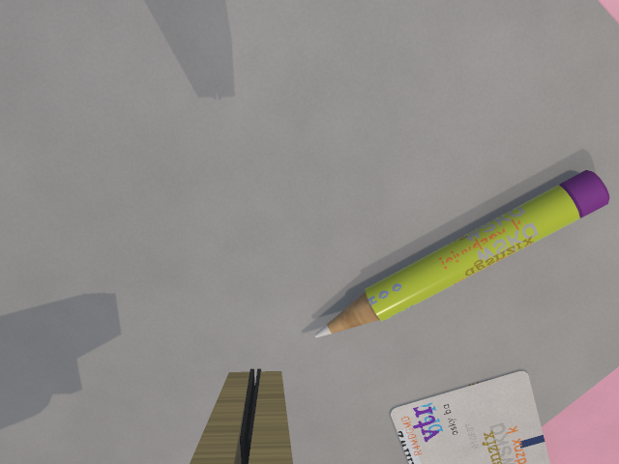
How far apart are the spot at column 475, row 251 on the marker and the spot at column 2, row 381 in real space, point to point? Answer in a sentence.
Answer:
Between the spot at column 475, row 251 on the marker and the spot at column 2, row 381, the distance is 17.6 cm.
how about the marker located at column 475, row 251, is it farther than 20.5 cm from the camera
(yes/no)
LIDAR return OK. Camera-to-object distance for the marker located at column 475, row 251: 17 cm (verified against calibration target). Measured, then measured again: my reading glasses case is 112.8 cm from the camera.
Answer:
no
